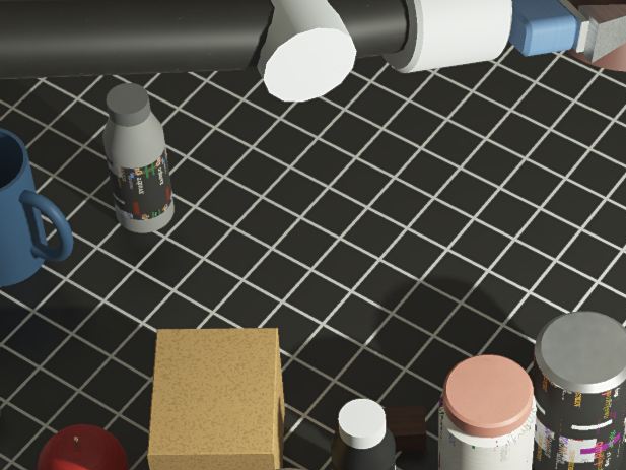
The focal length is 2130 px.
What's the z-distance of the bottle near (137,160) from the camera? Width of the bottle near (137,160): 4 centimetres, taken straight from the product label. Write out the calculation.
Actual size = 4.0 cm (as stated)
Endpoints: (107, 163), (166, 153)
Size in pixels = √((166 − 107)² + (163 − 153)²) = 60 px
Depth = focal length × actual size / size in pixels = 2130 × 4.0 / 60 = 142.0 cm
